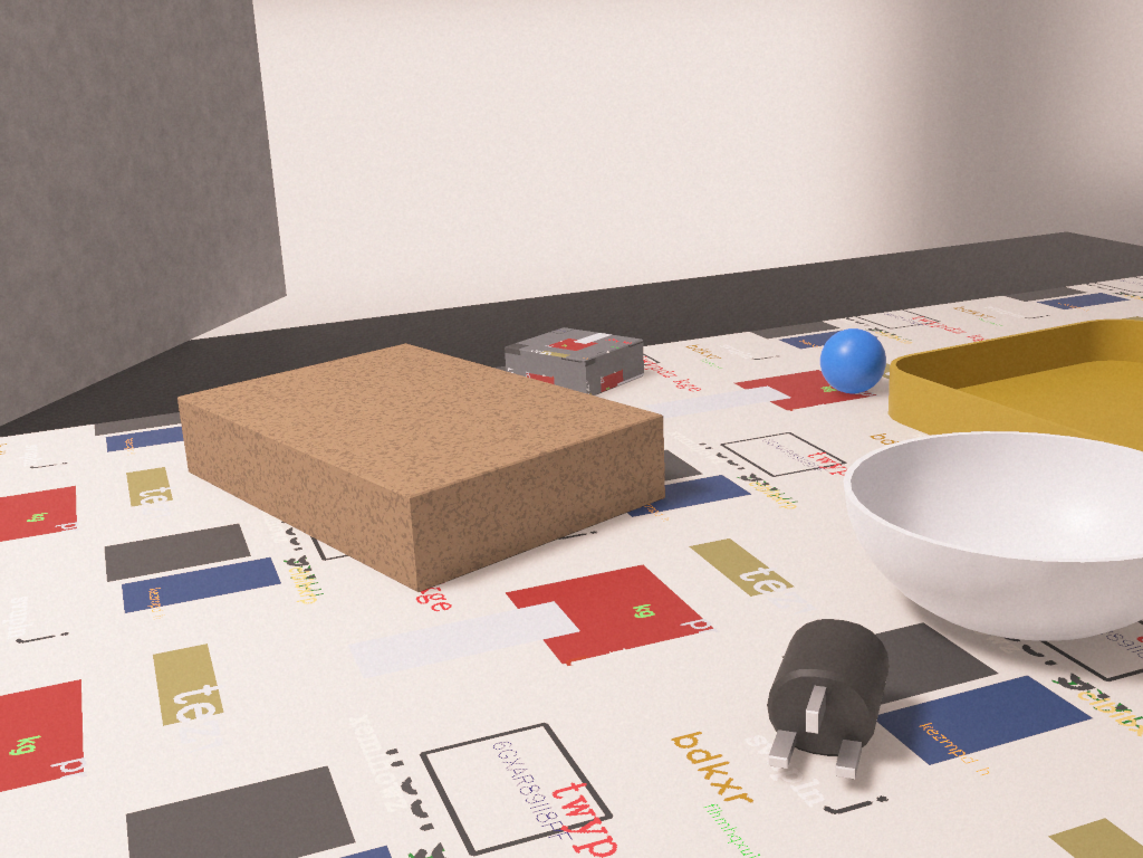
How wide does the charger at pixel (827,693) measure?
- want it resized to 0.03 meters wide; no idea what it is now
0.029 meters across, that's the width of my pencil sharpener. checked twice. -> The charger at pixel (827,693): about 0.036 meters.
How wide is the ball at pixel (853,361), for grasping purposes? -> Somewhere near 0.041 meters.
